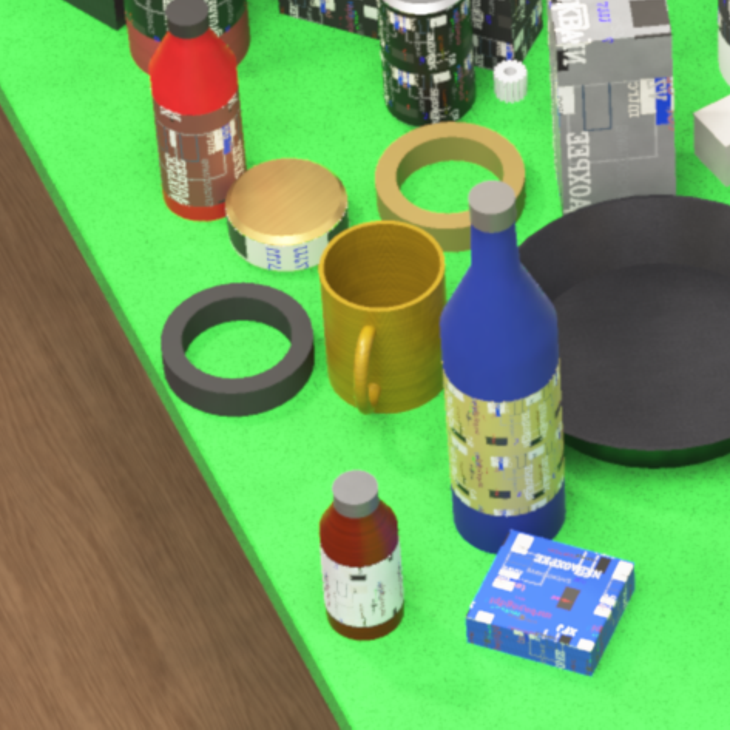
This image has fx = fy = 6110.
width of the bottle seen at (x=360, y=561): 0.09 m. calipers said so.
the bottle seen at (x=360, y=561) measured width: 0.09 m
